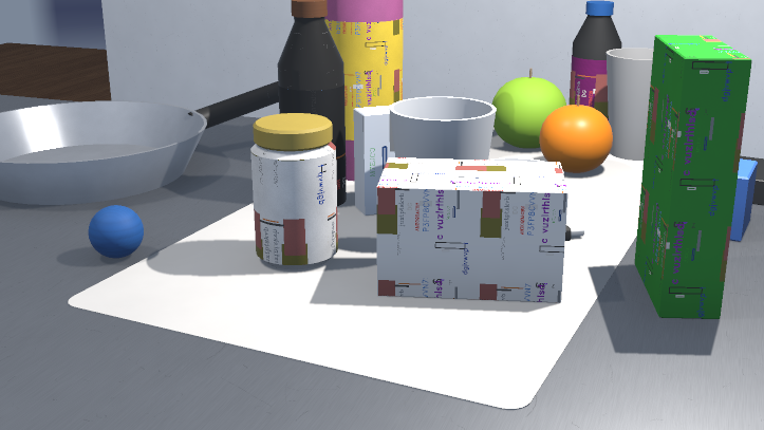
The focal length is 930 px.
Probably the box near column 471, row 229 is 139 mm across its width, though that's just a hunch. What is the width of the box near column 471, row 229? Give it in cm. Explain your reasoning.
Depth ≈ 61.7 cm
Edges: (376, 225), (565, 232)
Size in pixels = sqrt((565 - 376)^2 + (232 - 225)^2) = 189 px
True size = depth * size in pixels / focal length = 61.7 * 189 / 930 = 12.5 cm
